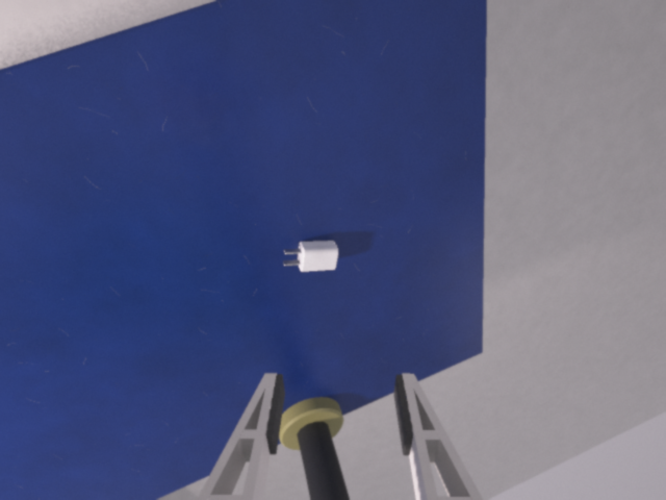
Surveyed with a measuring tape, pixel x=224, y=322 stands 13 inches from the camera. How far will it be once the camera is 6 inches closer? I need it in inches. 7
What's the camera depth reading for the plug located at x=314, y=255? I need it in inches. 11.7
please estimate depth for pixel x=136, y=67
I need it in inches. 8.2
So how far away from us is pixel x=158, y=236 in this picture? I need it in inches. 10.5
